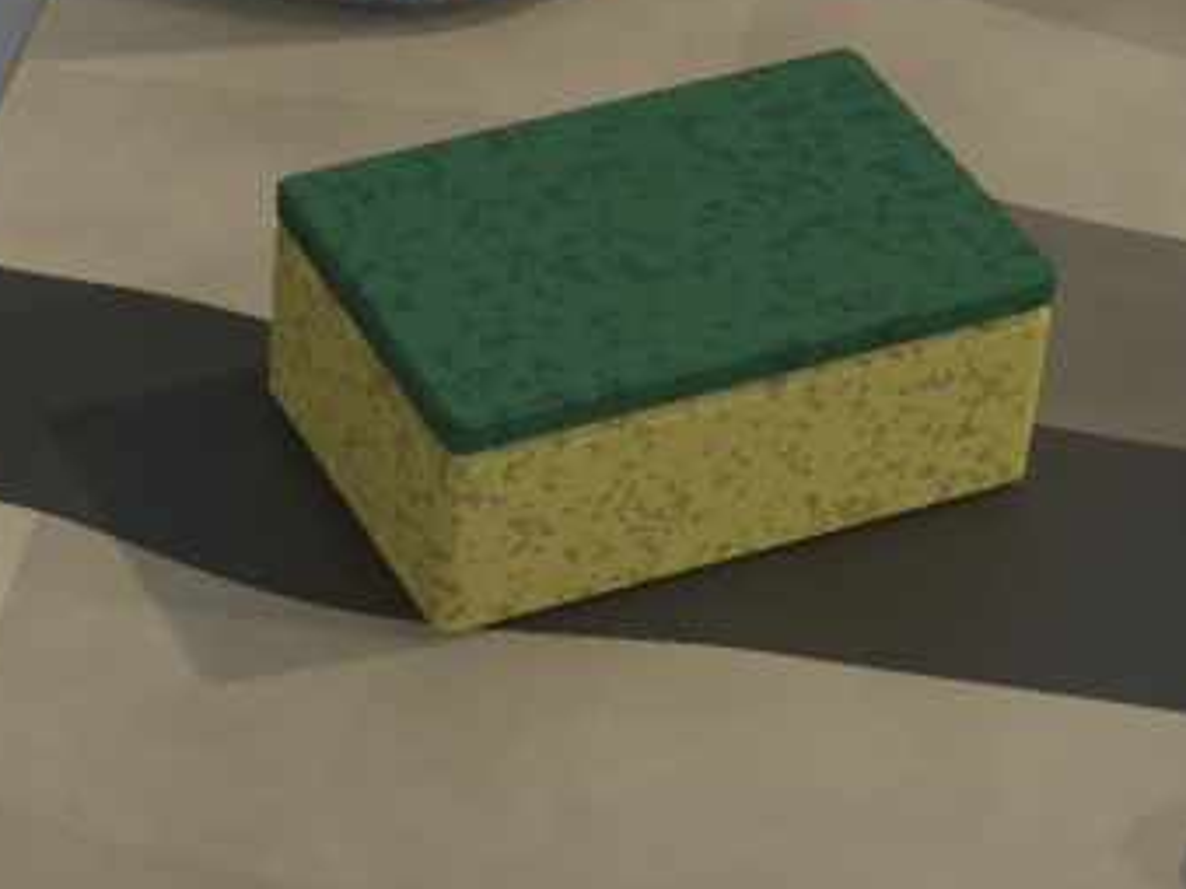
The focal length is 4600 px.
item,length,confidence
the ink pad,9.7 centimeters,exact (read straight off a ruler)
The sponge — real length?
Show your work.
Distance ≈ 61.2 cm
Endpoints: (296, 420), (1035, 249)
Size in pixels = √((1035 - 296)² + (420 - 249)²) = 759 px
Real size = distance × size in pixels / focal length = 61.2 × 759 / 4600 = 10.1 cm
